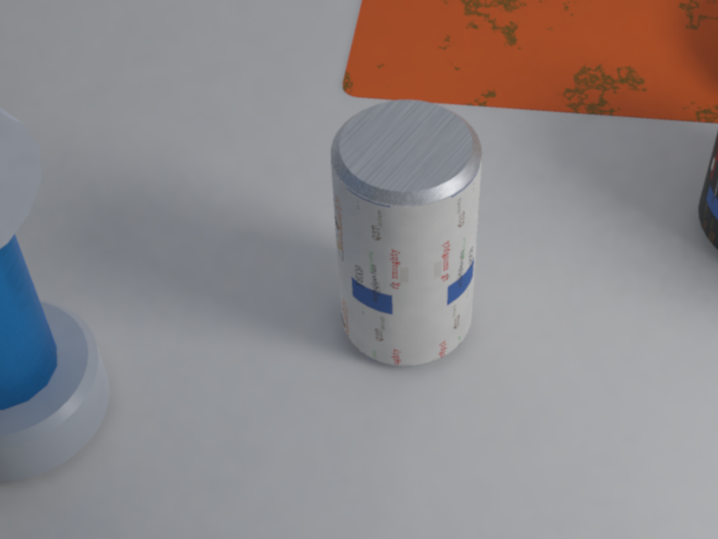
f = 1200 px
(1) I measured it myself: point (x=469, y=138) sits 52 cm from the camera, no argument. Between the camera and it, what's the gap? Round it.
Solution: 52 cm
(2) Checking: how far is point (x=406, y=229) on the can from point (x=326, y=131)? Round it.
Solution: 21 cm
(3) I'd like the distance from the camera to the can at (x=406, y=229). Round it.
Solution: 51 cm
